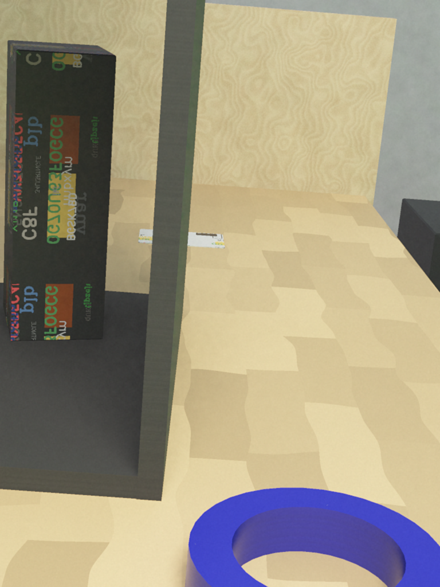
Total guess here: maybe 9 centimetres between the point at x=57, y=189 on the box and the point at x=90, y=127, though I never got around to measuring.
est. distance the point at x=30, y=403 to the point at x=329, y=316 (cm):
32
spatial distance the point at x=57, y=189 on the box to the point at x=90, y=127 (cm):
5
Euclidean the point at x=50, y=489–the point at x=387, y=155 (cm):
376
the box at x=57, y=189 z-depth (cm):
66
